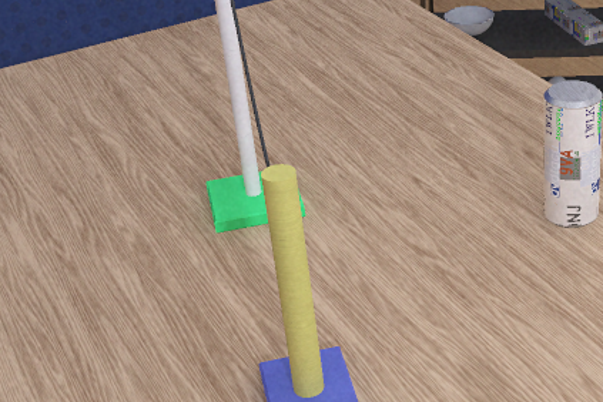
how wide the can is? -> Maybe 5.1cm.
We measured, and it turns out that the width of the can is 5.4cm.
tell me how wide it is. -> The answer is 5.4cm.
